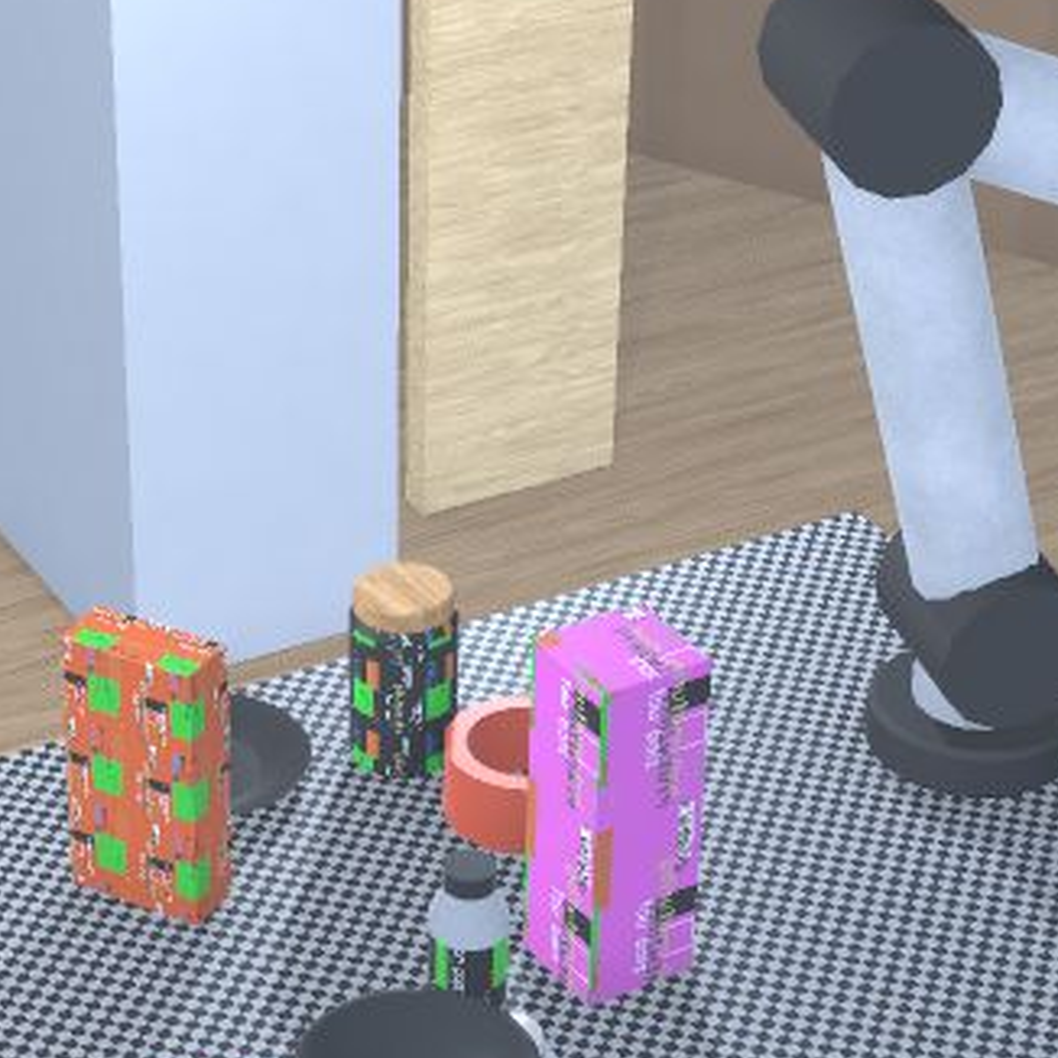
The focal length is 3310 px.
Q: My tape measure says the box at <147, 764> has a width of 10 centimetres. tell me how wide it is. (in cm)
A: 10 centimetres
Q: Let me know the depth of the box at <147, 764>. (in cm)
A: 193 centimetres
